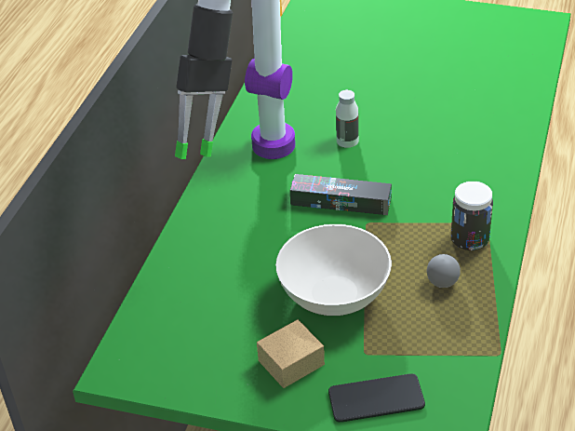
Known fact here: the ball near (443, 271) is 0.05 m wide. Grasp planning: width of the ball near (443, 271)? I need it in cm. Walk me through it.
Real span = 5.0 cm (from the question)
No estimate is needed, so the answer is 5.0 cm.
